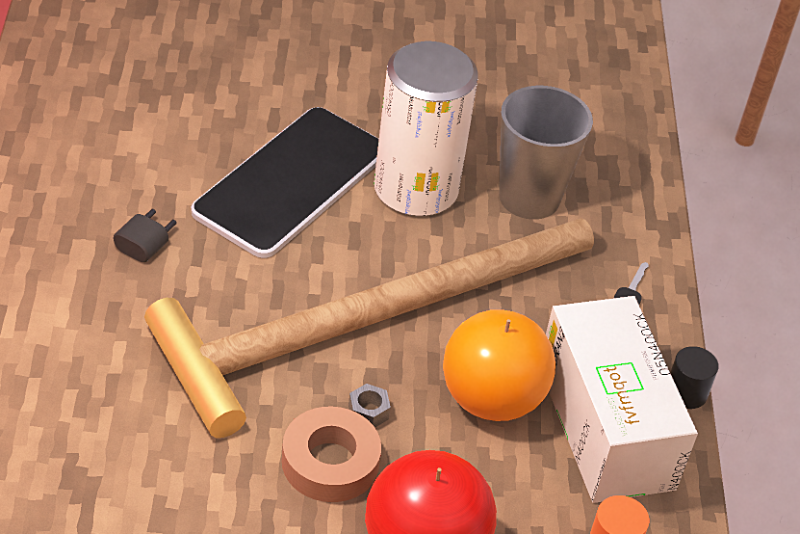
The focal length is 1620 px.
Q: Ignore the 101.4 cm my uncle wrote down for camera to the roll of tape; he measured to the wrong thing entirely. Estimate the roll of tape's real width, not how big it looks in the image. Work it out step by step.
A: Depth: about 106.0 cm
Opposite edges: (282, 454), (380, 454)
Size in pixels = 380 - 282 = 98 px
Real size = depth * size in pixels / focal length = 106.0 * 98 / 1620 = 6.4 cm
